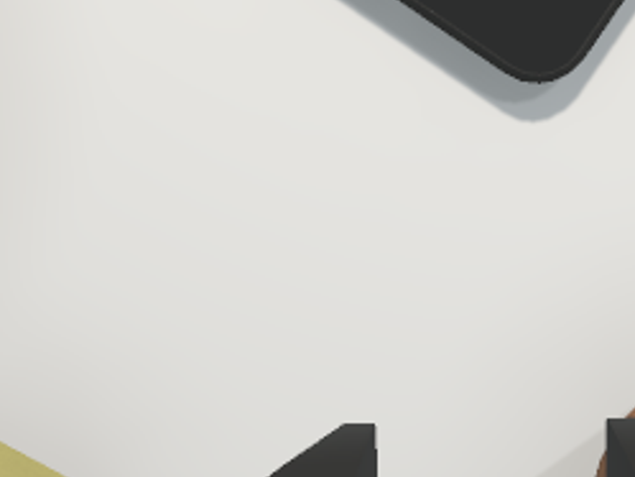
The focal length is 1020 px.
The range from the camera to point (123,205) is 21.3 cm.
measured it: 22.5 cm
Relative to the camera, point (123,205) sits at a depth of 22.5 cm.
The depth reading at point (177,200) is 22.3 cm.
